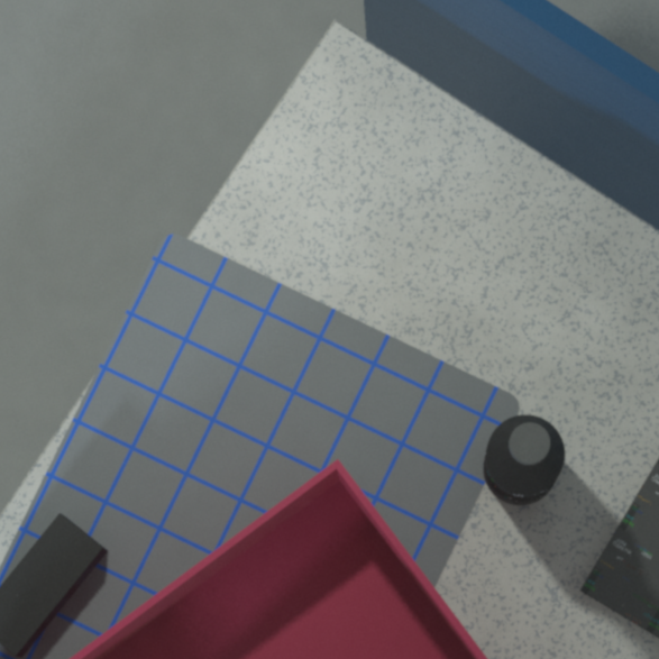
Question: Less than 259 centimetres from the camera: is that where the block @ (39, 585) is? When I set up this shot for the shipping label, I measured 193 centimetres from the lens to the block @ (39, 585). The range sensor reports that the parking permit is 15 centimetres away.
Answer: yes

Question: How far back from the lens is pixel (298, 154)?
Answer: That's 199 centimetres.

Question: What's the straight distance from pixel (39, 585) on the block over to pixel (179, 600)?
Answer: It comes to 8 centimetres.

